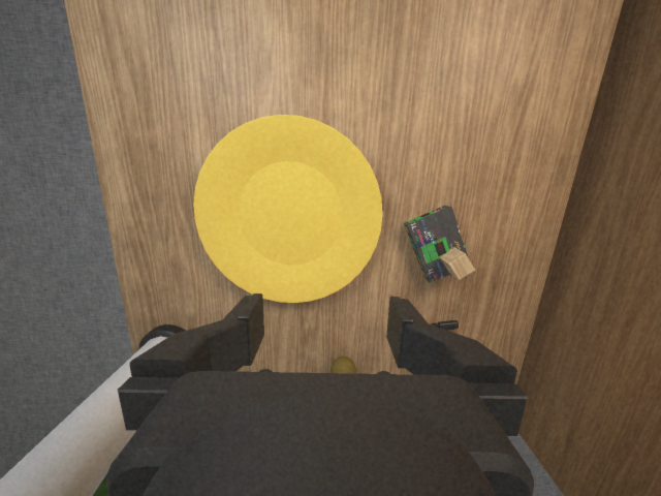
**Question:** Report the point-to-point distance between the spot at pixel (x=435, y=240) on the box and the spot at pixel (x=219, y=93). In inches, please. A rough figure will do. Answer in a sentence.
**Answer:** It's about 14 inches.

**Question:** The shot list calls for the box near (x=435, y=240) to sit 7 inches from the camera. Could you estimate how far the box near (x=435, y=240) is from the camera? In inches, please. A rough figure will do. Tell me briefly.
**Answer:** Roughly 15 inches from the viewpoint.

